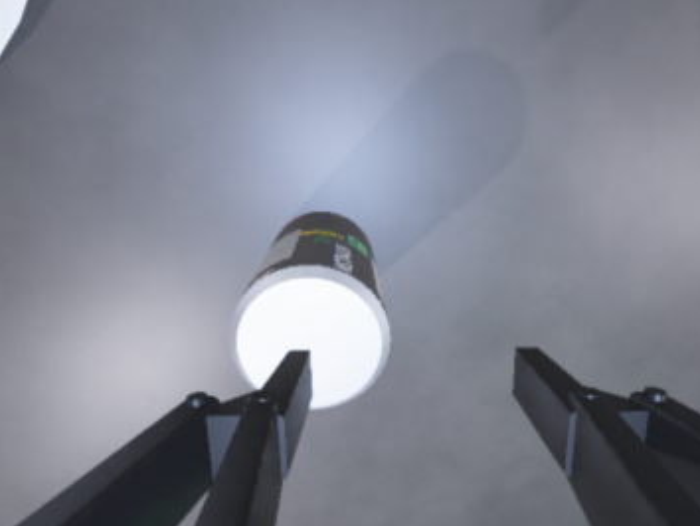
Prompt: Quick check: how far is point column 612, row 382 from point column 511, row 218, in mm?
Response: 157

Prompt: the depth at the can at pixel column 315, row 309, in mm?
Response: 181

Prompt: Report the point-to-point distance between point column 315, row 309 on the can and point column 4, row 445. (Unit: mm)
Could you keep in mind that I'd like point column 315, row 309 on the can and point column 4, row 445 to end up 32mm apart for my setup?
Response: 308

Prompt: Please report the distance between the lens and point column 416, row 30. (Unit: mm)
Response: 264

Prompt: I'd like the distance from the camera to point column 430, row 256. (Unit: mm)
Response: 302

